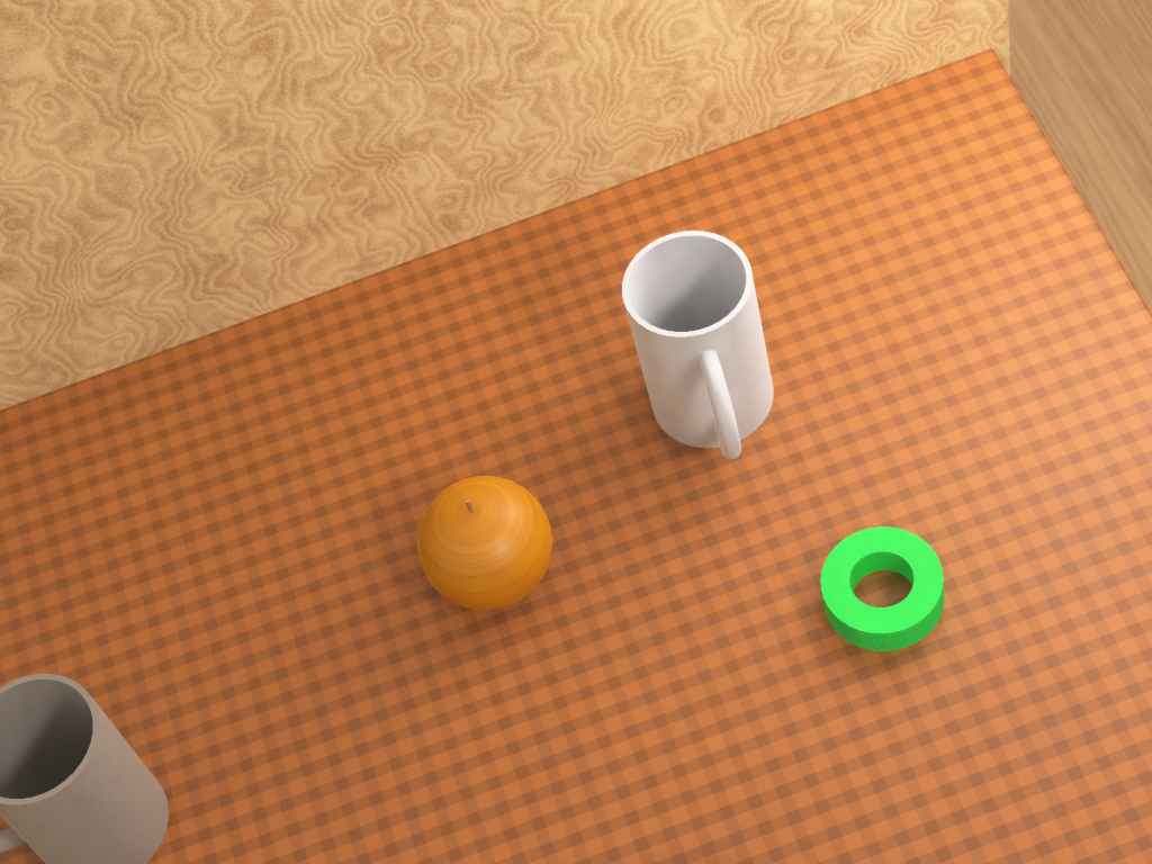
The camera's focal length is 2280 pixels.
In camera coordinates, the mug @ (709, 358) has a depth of 45 inches.
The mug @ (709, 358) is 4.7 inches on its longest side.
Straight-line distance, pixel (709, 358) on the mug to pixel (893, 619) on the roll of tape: 6.2 inches.
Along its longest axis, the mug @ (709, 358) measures 4.7 inches.
